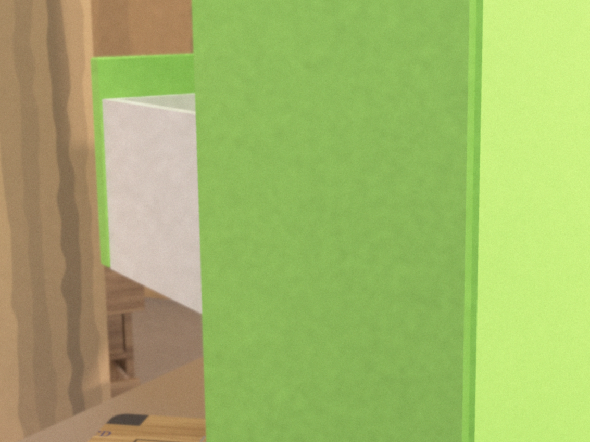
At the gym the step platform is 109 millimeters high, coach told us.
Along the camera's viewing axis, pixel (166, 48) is 3930 millimeters out.
